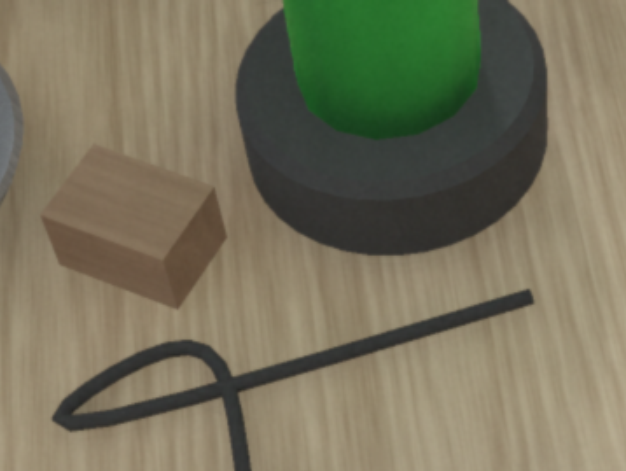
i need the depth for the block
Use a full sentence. Along the camera's viewing axis, the block is 21.3 inches out.
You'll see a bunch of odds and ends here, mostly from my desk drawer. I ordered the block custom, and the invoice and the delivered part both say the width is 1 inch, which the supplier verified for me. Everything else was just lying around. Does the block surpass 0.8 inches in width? Yes
